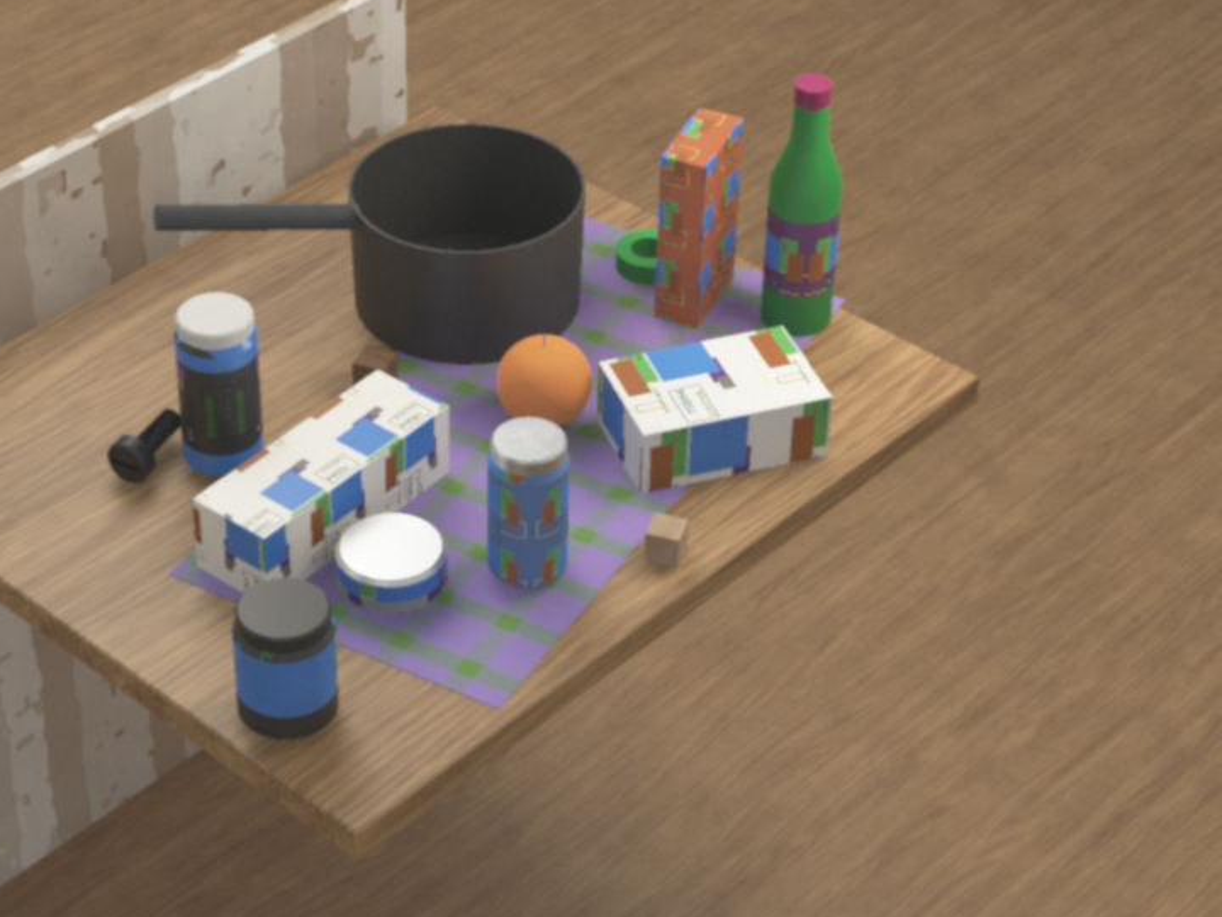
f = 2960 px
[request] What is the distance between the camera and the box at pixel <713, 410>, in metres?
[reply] Approx. 2.32m.
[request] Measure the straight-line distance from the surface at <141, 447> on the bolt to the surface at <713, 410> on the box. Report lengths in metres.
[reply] Approx. 0.45m.
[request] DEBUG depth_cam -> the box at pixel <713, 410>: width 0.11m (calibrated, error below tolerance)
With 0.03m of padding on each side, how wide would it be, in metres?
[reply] 0.17m.
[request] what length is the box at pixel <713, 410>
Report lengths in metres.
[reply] Approx. 0.17m.
